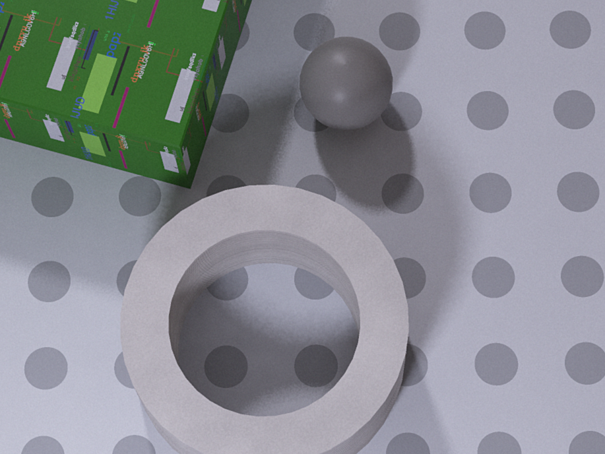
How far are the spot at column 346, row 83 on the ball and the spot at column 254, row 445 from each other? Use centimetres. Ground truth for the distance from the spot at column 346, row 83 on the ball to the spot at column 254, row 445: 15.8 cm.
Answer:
15.8
